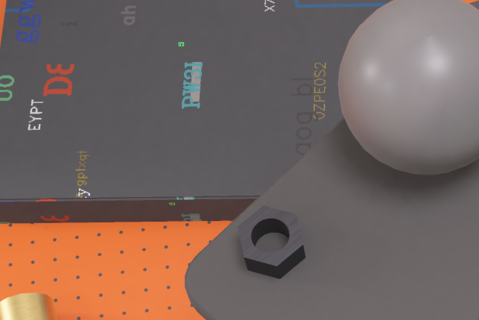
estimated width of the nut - 0.7 in
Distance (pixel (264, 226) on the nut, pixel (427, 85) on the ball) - 2.9 in
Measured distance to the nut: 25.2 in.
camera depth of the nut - 25.2 in
